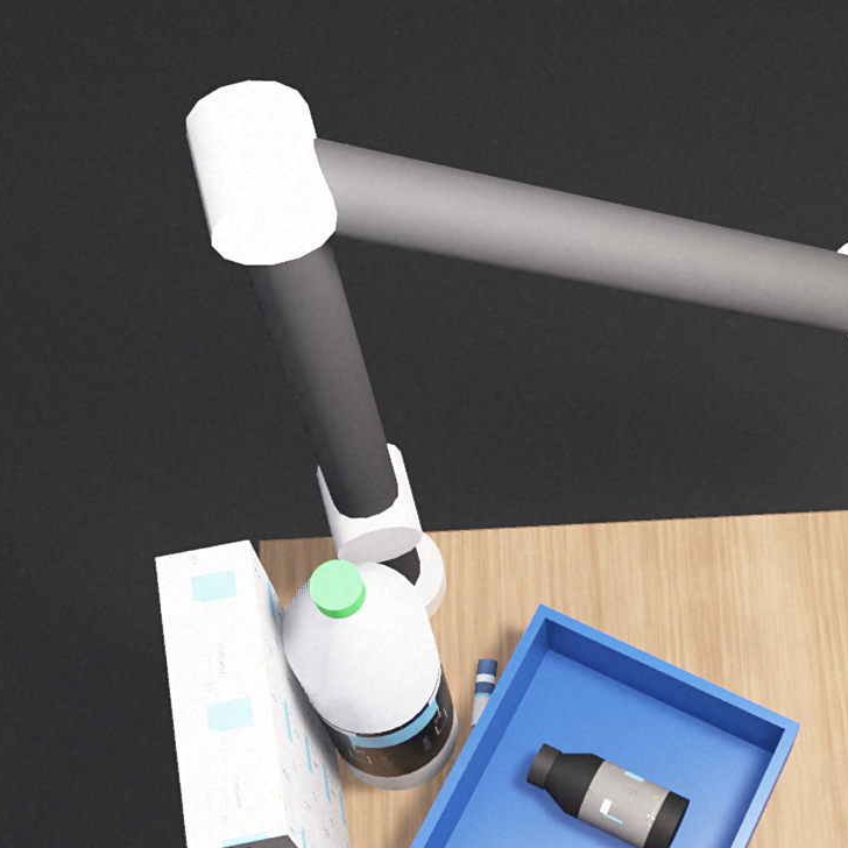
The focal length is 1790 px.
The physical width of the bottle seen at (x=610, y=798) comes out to 1.7 in.
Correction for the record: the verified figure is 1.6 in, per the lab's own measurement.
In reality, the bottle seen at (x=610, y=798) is 1.6 in wide.
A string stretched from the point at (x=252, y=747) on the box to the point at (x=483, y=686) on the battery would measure 12.3 in.
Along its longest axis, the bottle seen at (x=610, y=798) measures 4 in.
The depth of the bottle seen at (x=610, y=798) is 45.1 in.
